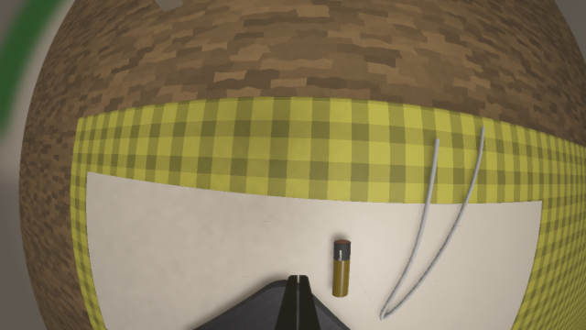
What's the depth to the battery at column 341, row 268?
~6.3 in

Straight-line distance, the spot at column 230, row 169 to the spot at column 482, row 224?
~10.5 in

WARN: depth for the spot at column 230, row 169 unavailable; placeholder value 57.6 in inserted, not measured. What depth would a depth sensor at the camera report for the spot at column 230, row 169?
~7.5 in

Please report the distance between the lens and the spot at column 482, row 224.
~6.3 in

